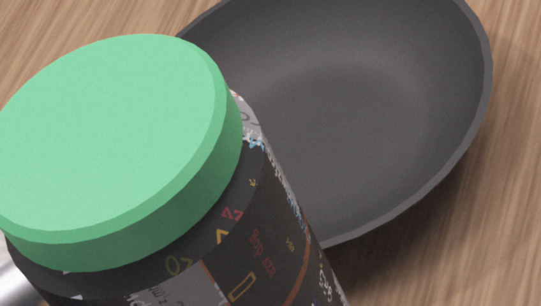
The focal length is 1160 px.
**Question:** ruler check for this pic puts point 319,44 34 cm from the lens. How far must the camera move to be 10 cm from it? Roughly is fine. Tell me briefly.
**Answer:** That would be 24 cm.

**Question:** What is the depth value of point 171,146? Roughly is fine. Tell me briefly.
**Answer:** The camera is separated from point 171,146 by 19 cm.

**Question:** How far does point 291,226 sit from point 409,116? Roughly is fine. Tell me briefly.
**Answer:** Point 409,116 and point 291,226 are 11 cm apart.

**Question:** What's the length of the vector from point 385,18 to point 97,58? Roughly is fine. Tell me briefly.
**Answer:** In the real scene, point 385,18 and point 97,58 are separated by 14 cm, point to point.

